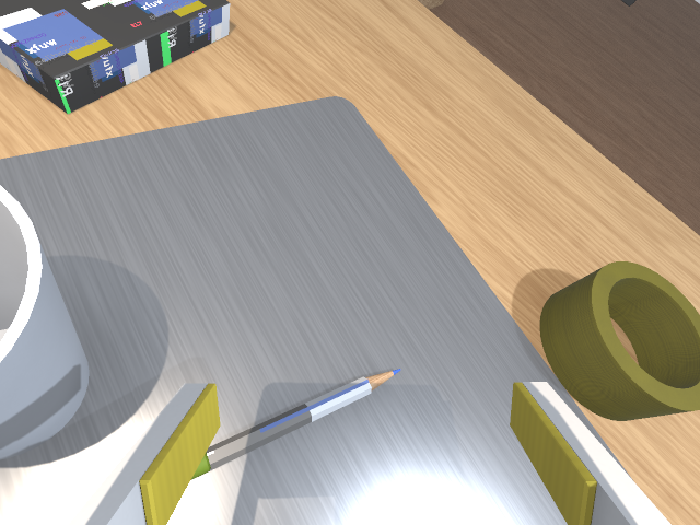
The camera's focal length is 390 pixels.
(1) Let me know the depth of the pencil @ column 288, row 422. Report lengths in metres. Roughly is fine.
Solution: 0.2
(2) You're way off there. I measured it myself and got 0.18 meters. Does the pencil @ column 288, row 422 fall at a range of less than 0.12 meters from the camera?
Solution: no
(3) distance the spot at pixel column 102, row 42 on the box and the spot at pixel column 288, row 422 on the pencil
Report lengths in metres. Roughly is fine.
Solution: 0.24
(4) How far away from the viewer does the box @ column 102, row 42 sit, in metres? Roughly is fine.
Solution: 0.23
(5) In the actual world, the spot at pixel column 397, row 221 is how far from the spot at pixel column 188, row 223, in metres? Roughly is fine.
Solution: 0.13
